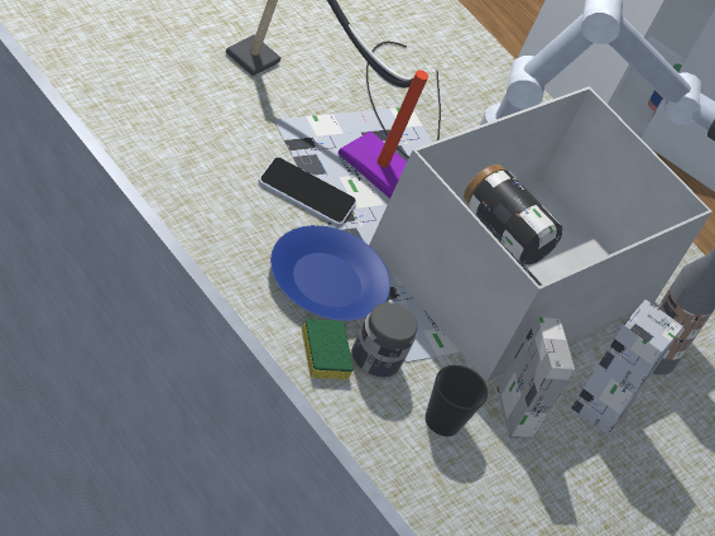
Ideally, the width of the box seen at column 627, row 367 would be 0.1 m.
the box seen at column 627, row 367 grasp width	0.07 m
